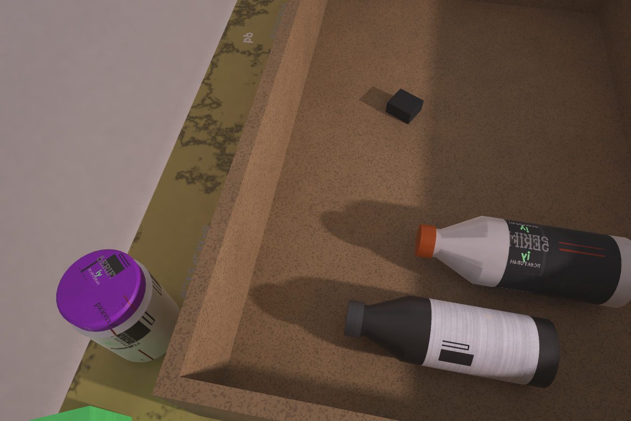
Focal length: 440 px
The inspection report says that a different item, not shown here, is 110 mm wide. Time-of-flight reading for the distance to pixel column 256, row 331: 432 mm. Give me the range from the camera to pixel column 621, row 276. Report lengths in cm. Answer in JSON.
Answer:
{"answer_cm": 39.3}
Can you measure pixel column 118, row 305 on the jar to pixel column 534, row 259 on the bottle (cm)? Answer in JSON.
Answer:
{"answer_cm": 35.4}
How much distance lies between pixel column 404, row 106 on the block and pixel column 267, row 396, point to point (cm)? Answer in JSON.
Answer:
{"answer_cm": 39.8}
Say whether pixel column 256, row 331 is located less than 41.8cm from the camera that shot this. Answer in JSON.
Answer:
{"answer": false}
